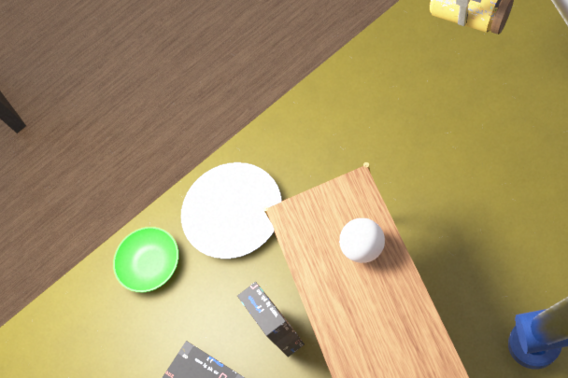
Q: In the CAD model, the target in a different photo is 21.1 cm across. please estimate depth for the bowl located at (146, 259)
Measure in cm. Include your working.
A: Physical size ≈ 13.7 cm
Edge pixels: (121, 283), (169, 235)
Size in pixels = √((169 - 121)² + (283 - 235)²) = 68 px
Focal length ≈ 650 px
Depth = focal length · physical size / size in pixels = 650 · 13.7 / 68 = 131.0 cm
